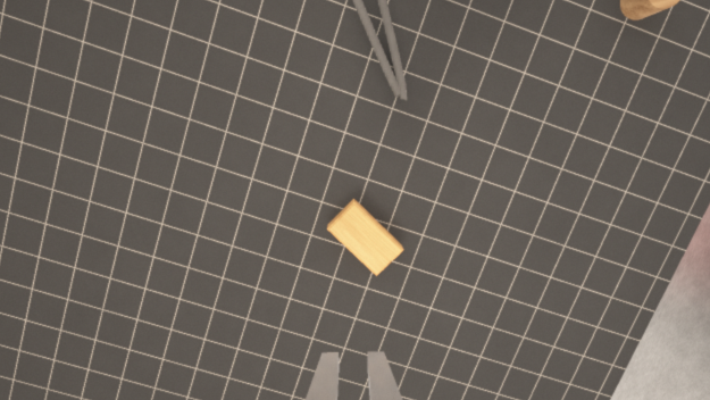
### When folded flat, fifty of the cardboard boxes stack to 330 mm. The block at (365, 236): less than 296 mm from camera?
Yes

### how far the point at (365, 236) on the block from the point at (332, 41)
About 130 mm apart.

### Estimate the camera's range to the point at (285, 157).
Roughly 250 mm.

